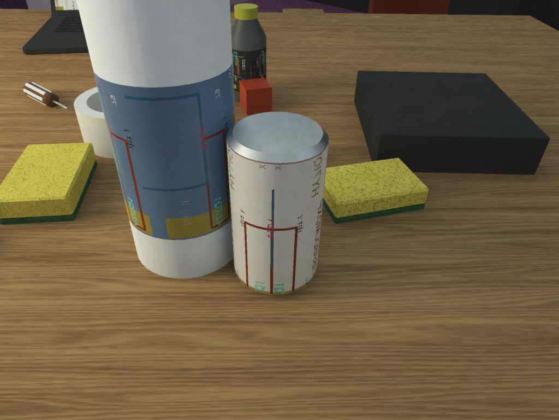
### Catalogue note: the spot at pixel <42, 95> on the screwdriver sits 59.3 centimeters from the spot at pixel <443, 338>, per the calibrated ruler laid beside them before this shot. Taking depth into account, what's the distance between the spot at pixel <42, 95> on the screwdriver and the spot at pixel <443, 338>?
No need to estimate: it's 59.3 centimeters.

